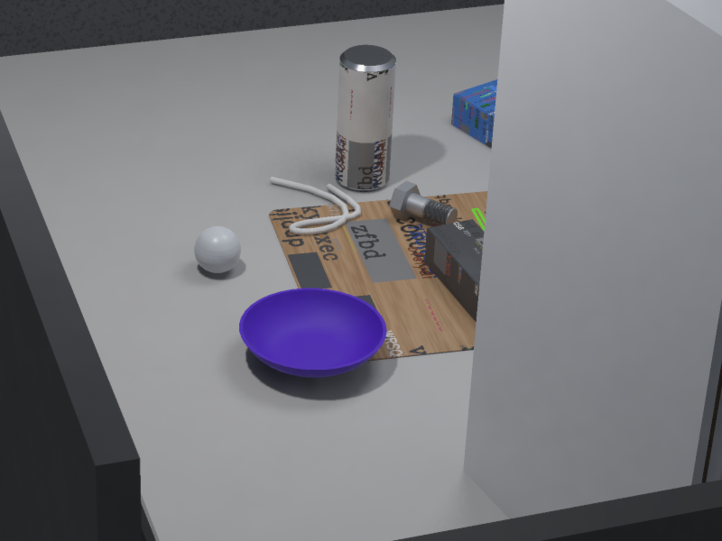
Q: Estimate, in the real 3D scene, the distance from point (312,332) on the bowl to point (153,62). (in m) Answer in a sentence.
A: It comes to 0.54 meters.
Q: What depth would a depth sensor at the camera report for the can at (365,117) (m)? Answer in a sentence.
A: The can at (365,117) sits about 1.9 meters away.
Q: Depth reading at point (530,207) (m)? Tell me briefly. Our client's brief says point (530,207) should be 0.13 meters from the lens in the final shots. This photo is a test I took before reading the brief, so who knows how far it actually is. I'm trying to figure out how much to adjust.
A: 1.41 meters, roughly.
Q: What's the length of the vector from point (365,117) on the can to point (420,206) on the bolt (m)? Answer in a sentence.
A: I get 0.1 meters.
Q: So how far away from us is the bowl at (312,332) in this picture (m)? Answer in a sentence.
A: It's about 1.73 meters away.
